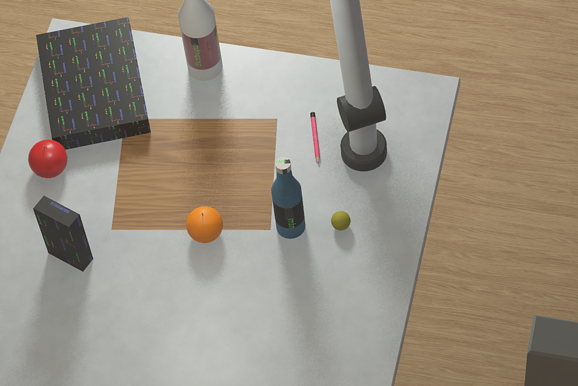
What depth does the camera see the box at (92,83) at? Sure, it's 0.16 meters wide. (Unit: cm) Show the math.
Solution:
Physical size = 16.0 cm (as stated)
Endpoints: (45, 93), (139, 75)
Apparent size = √((139 − 45)² + (93 − 75)²) = 96 px
Focal length ≈ 1790 px
Depth = focal length × physical size ÷ apparent size = 1790 × 16.0 ÷ 96 = 298.3 cm
